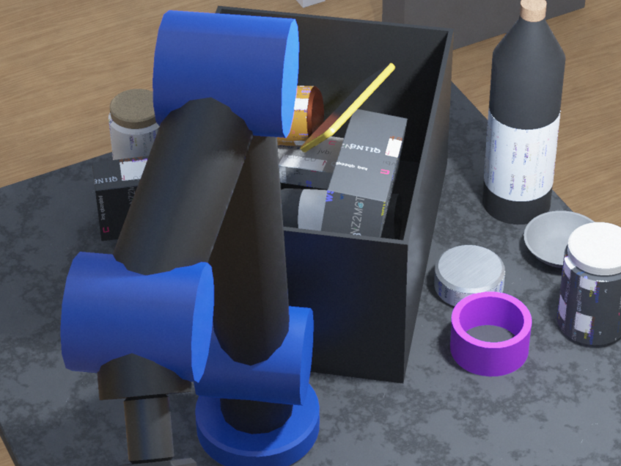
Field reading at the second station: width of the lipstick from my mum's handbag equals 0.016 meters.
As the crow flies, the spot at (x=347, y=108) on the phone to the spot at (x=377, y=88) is 0.18 meters.
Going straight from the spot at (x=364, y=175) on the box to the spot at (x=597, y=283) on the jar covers 0.3 meters.
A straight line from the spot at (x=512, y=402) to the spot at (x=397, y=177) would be 0.41 meters long.
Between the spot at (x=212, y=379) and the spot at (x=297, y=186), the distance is 0.39 meters.
